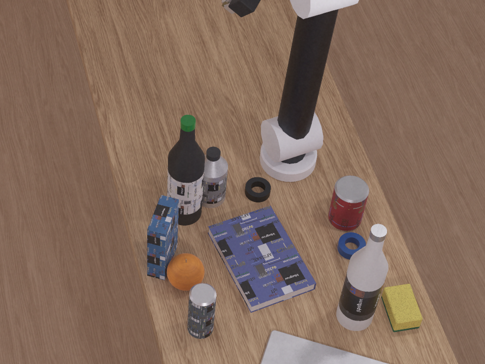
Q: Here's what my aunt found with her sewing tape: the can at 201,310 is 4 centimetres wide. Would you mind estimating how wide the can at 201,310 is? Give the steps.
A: Actual size ≈ 4.0 cm (from the question)
There's nothing to calculate: the width is 4.0 cm.
